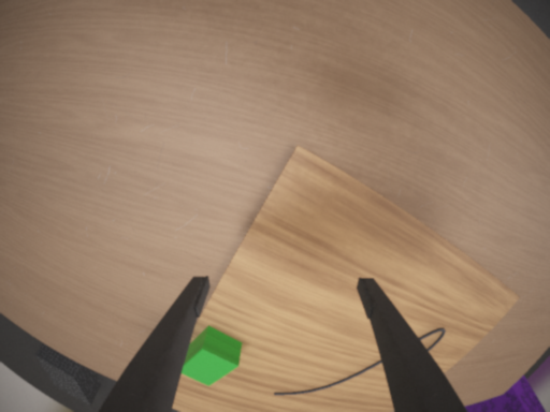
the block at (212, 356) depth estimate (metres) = 0.195
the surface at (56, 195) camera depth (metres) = 0.178
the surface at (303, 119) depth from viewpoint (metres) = 0.157
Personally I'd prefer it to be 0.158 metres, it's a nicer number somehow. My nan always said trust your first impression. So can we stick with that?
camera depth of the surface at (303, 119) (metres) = 0.157
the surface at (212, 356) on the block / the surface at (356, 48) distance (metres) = 0.257
